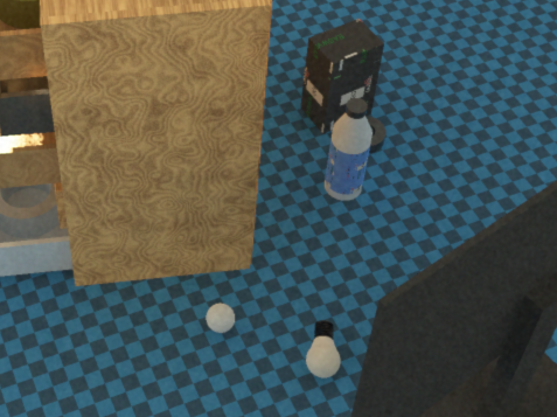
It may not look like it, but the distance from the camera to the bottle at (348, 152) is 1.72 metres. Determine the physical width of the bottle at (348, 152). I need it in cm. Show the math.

Depth ≈ 172.0 cm (your figure)
Edge pixels: (330, 145), (368, 152)
Size in pixels = sqrt((368 - 330)^2 + (152 - 145)^2) = 39 px
Focal length ≈ 1040 px
True size = depth * size in pixels / focal length = 172.0 * 39 / 1040 = 6.5 cm
